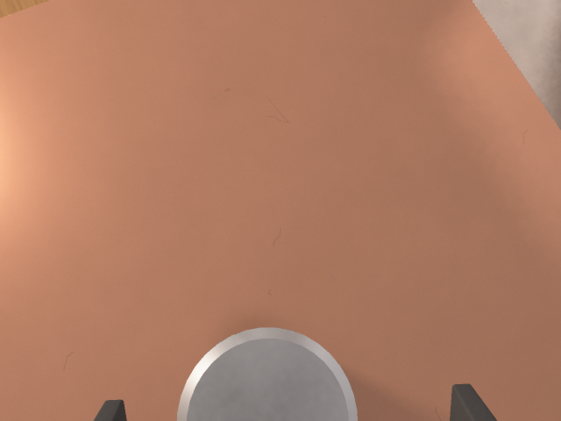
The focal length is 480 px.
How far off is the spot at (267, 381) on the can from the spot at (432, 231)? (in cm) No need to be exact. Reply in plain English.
Around 19 cm, point to point.

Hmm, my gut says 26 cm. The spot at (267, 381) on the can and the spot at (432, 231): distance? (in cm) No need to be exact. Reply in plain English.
Around 19 cm.

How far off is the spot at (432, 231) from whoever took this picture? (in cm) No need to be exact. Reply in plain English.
Roughly 32 cm from the viewpoint.

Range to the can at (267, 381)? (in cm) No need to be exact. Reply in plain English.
I'd say 18 cm.

